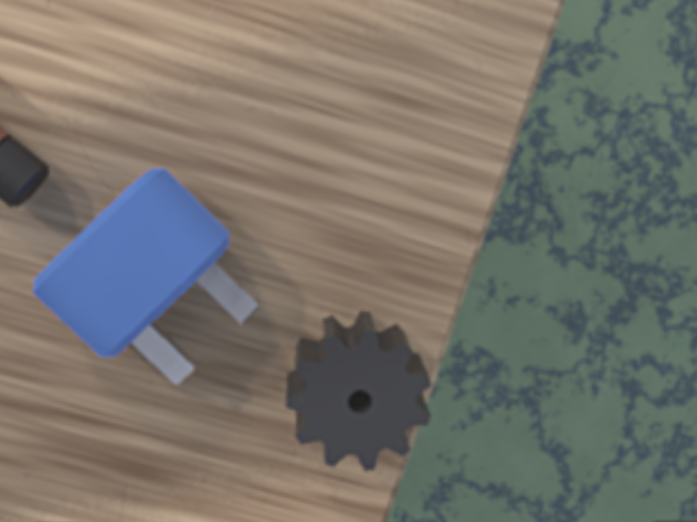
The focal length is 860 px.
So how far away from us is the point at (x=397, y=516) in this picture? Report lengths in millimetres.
That's 906 millimetres.
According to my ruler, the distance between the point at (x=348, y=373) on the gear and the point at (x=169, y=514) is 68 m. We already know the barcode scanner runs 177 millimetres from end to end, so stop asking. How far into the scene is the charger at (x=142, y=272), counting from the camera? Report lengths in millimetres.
It's 196 millimetres away.
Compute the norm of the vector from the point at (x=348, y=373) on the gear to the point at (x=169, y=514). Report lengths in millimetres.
Roughly 68 millimetres. The 68 m figure must have the wrong number or unit.
